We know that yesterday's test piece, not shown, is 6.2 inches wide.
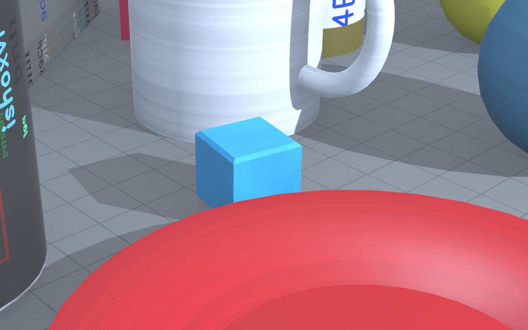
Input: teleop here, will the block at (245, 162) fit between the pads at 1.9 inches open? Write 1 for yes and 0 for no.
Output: 1
